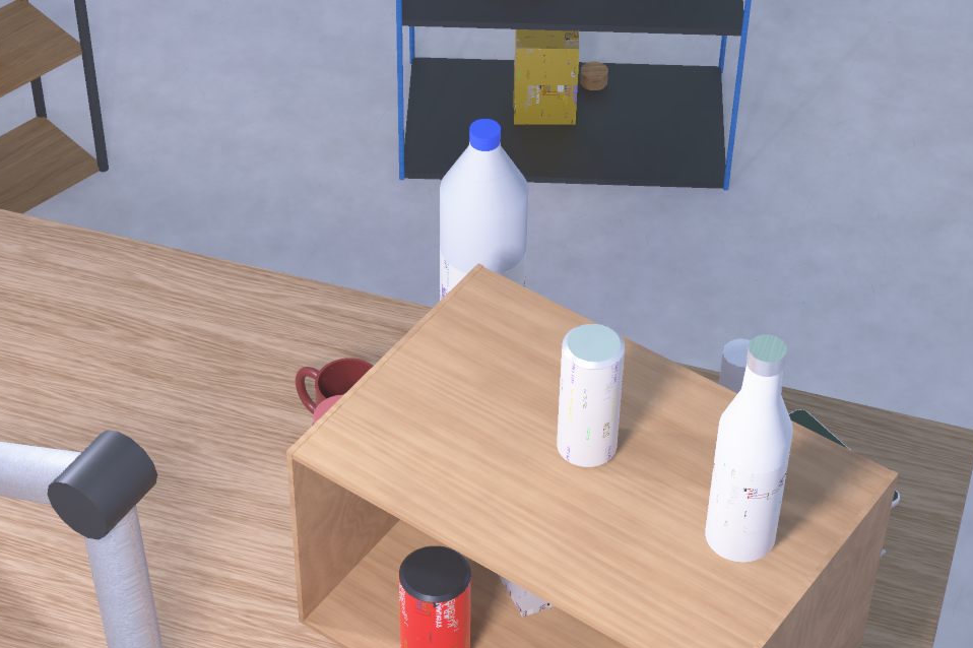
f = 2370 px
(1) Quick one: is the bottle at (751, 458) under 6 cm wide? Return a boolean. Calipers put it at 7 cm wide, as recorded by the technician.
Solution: false
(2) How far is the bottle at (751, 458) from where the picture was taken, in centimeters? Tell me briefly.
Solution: Depth: 231 cm.
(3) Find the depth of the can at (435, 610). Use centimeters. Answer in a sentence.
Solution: The depth is 260 cm.
